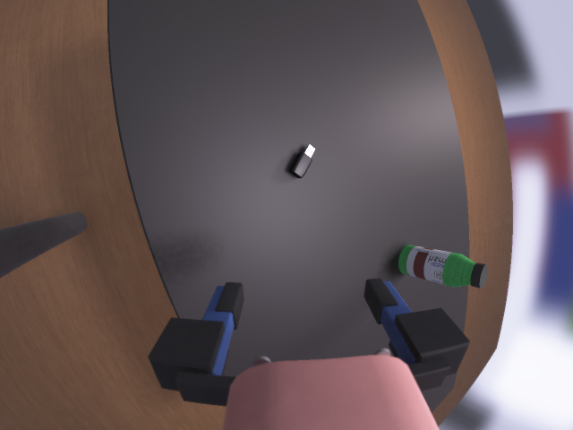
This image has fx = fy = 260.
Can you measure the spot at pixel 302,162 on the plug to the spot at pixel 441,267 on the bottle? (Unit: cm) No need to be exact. About 22 cm, straight-line.
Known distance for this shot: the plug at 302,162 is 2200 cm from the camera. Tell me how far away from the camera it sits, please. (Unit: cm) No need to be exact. 2200 cm can't be right. It looks like about 25 cm.
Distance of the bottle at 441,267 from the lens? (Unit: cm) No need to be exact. 29 cm or so.
